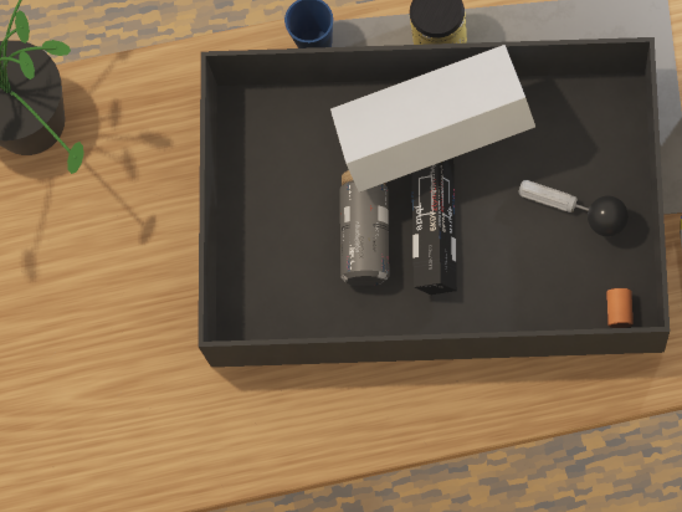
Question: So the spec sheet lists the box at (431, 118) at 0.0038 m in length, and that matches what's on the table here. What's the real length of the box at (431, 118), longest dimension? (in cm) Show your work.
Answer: 0.0038 m can't be right, so I'll go by the picture.
Distance from the camera ≈ 284.0 cm
Edge pixels: (343, 151), (520, 85)
Apparent span = sqrt((520 - 343)^2 + (151 - 85)^2) = 189 px
Focal length ≈ 2190 px
Physical span = distance from the camera * apparent span / focal length = 284.0 * 189 / 2190 = 24.5 cm
